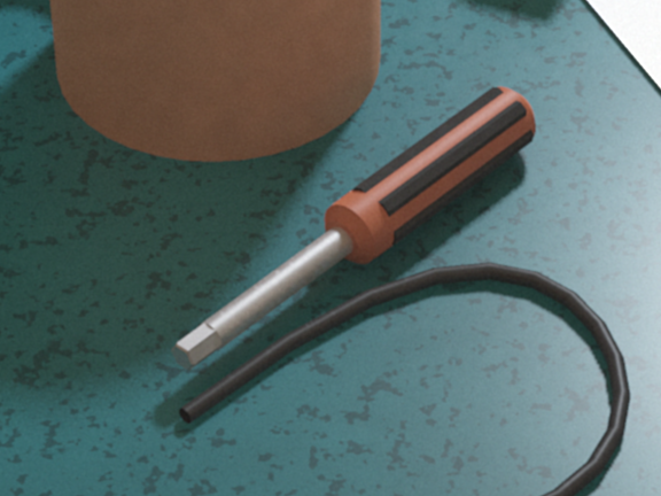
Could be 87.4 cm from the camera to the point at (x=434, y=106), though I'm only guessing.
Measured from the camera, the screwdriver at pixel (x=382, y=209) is 69.2 cm away.
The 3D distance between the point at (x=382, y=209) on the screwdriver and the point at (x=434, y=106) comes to 6.5 cm.
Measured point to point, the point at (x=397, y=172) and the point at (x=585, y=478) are 10.3 cm apart.
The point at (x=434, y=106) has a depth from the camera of 74.9 cm.
